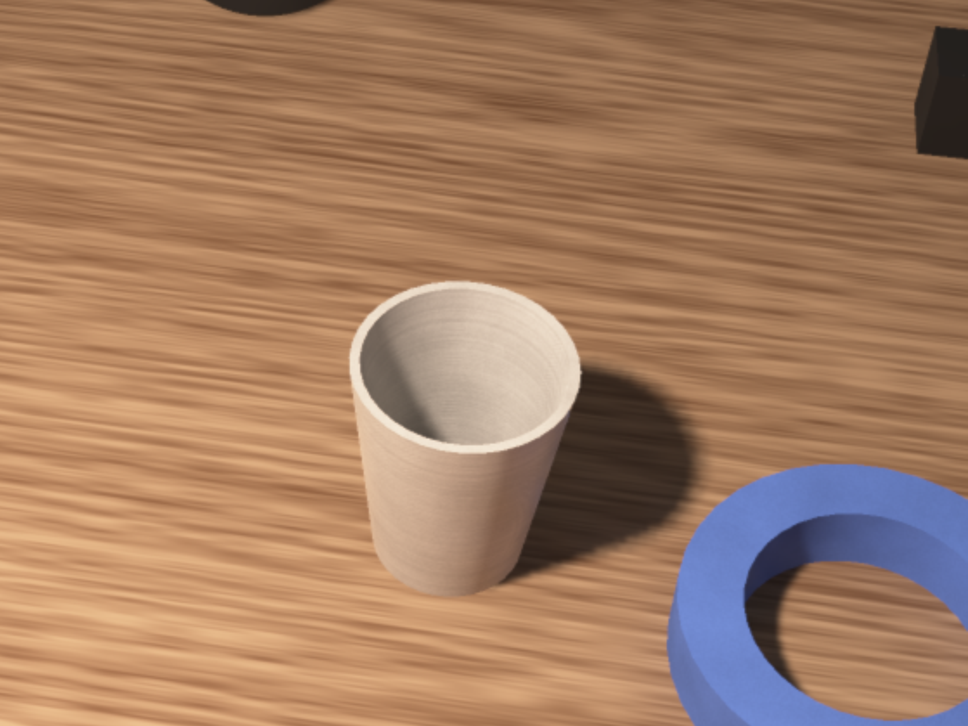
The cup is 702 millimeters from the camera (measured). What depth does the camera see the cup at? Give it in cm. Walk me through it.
Depth ≈ 70.2 cm (your figure)
So the depth is 70.2 cm.
